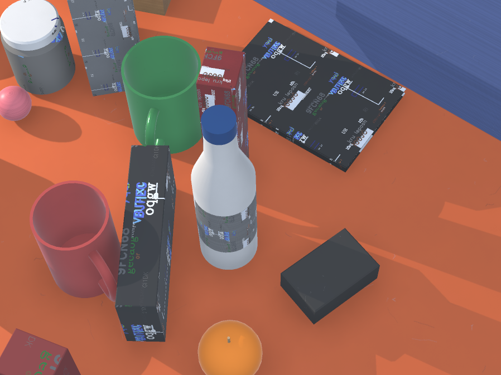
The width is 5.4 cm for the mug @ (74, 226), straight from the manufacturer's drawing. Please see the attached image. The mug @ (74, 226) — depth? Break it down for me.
Physical span ≈ 5.4 cm (your figure)
Edges: (43, 255), (116, 233)
Span in pixels = √((116 - 43)² + (255 - 233)²) = 76 px
Focal length ≈ 960 px
Depth = focal length · physical span / span in pixels = 960 · 5.4 / 76 = 68.2 cm
